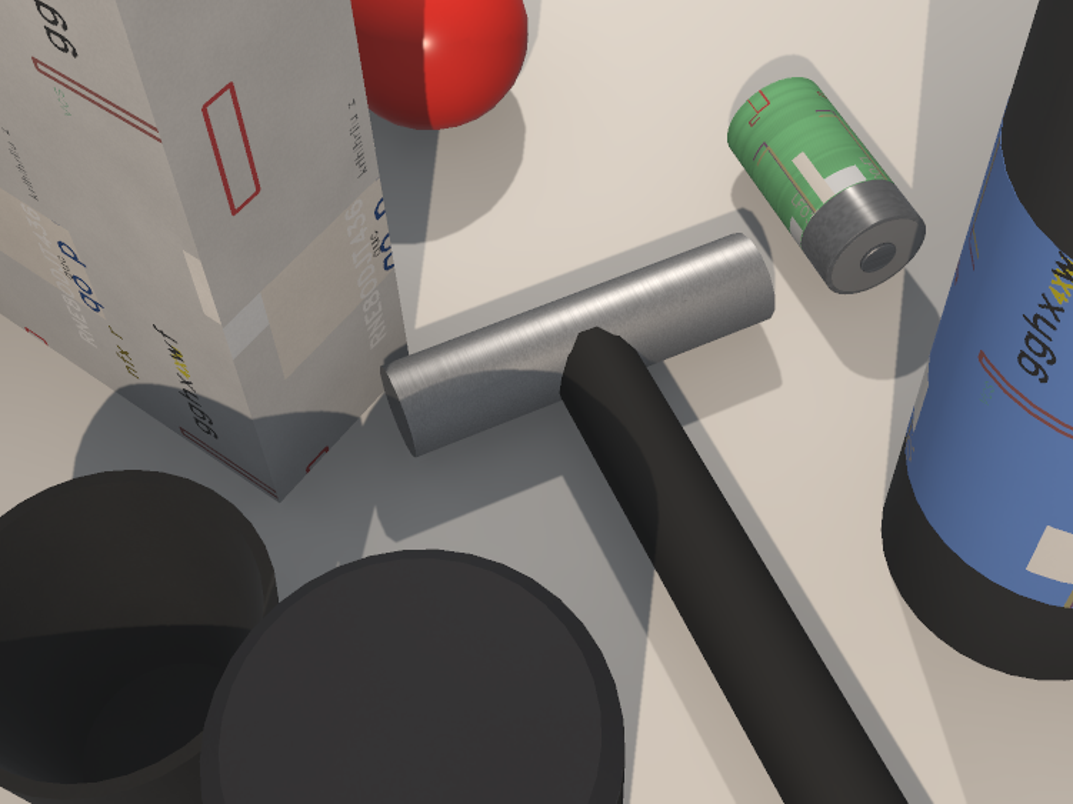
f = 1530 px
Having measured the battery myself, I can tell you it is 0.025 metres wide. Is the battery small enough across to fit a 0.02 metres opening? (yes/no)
no

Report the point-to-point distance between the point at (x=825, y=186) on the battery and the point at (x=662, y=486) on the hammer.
0.084 metres

